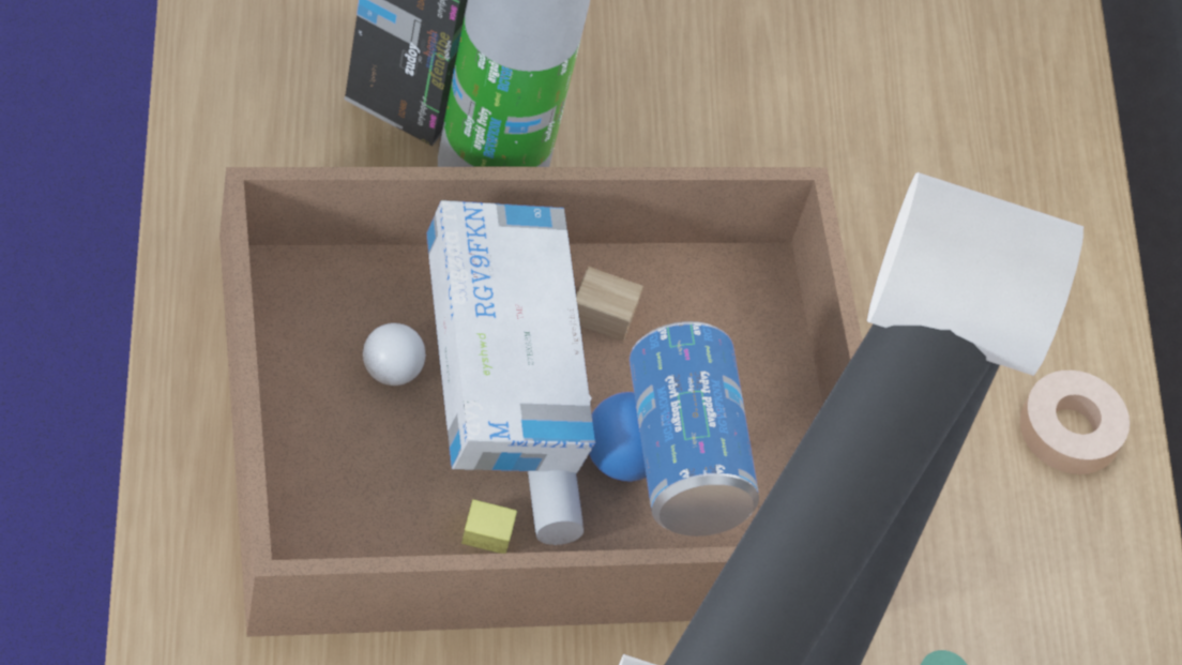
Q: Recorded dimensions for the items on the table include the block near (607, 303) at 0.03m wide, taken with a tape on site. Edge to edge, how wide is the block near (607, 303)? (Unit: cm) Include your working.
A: Actual size = 3.0 cm (given)
There's nothing to calculate: the width is 3.0 cm.
